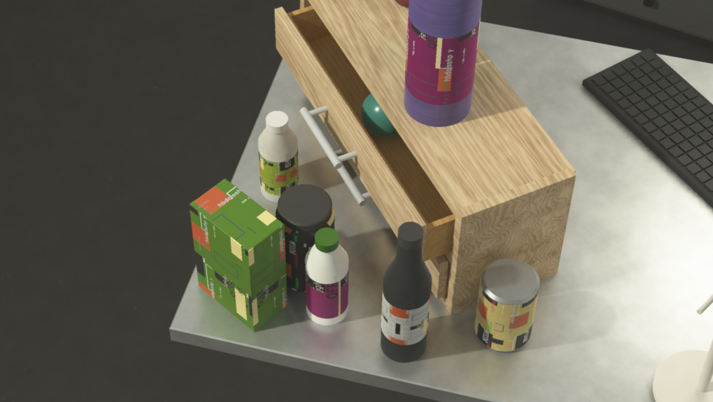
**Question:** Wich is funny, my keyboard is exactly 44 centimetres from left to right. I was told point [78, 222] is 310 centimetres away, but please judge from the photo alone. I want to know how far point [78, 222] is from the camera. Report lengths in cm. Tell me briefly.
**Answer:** Roughly 323 centimetres.

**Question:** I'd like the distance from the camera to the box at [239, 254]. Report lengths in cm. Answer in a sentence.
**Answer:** It's 179 centimetres away.

